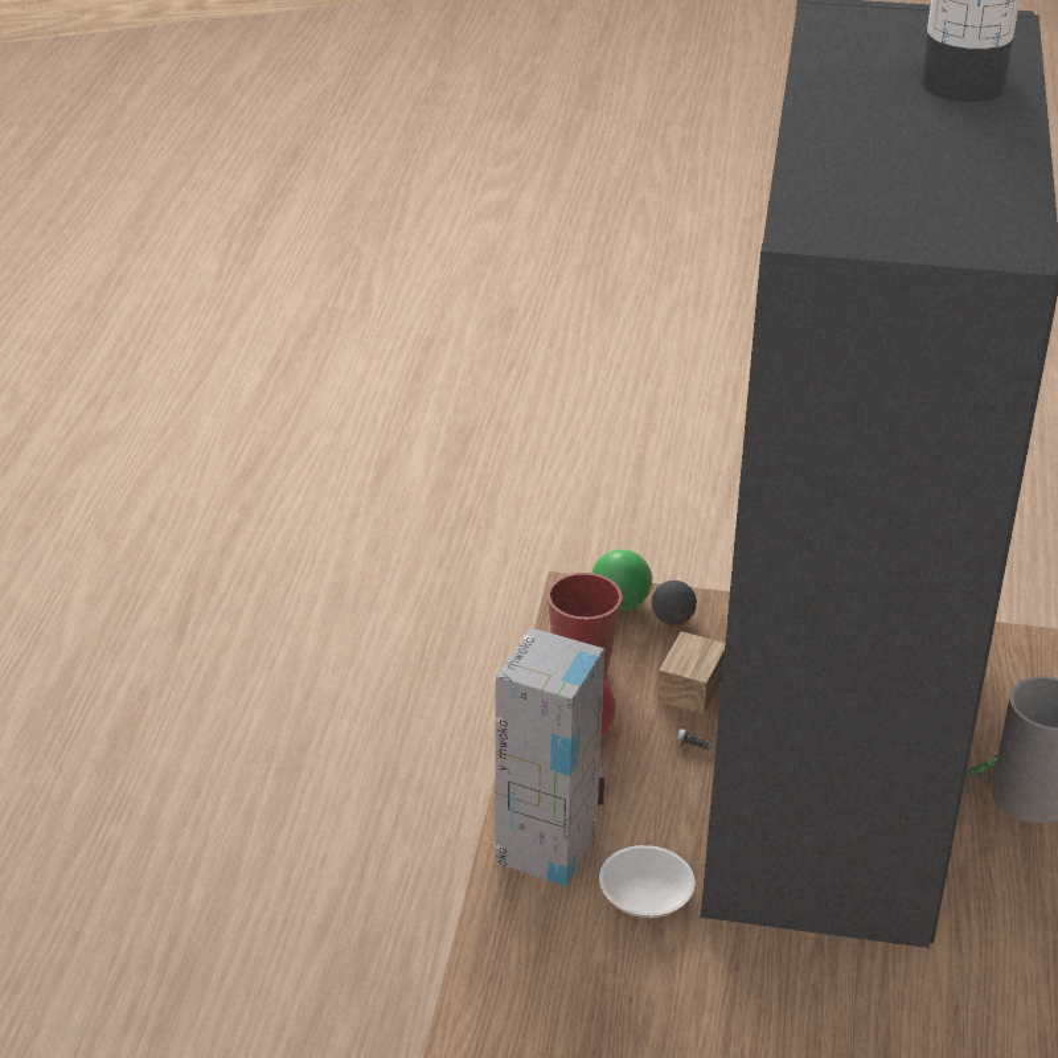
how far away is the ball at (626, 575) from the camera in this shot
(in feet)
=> Looks like 6.4 ft.
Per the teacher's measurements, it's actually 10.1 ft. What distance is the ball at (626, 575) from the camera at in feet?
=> The depth is 10.1 ft.
